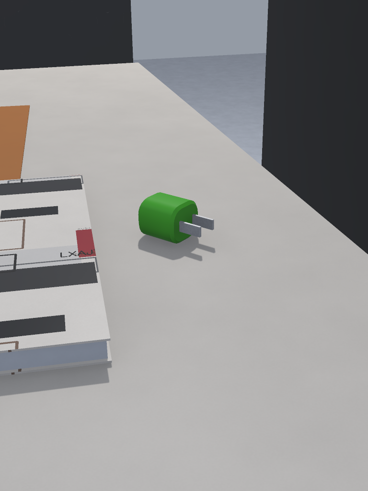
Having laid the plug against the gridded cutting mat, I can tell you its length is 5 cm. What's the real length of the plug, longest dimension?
5 cm
